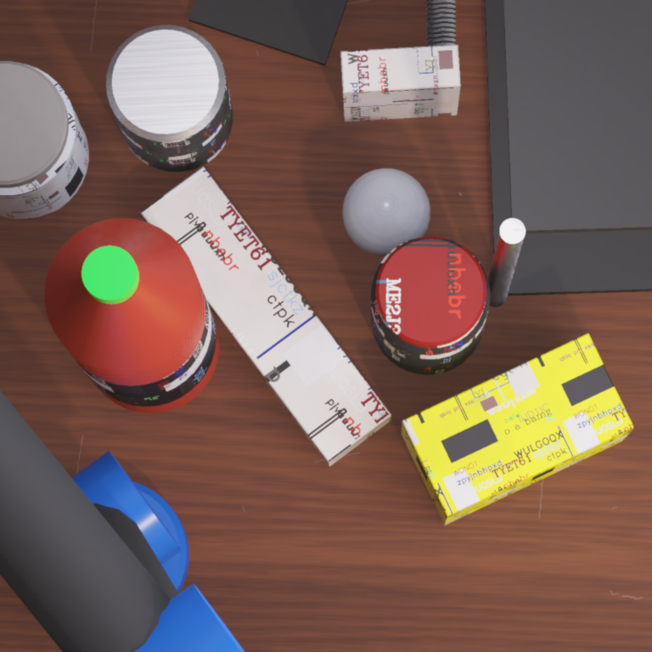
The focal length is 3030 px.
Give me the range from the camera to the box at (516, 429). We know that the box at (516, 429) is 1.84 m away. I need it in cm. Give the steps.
Depth = 184.0 cm (your figure)
Answer: 184.0 cm
